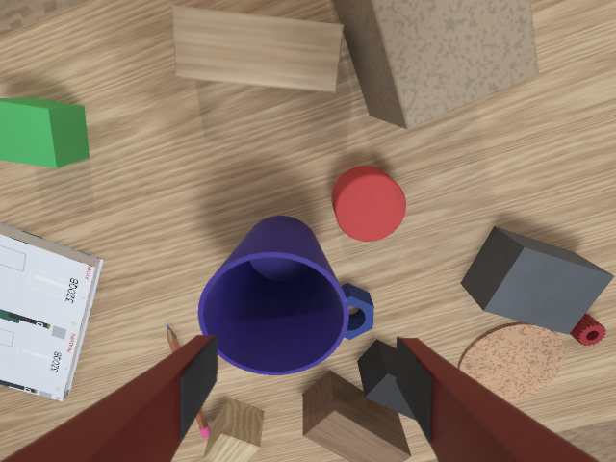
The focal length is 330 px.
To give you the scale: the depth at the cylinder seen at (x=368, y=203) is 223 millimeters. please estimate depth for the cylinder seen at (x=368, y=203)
223 millimeters
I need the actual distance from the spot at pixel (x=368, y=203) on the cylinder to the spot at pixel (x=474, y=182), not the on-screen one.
approximately 91 millimeters
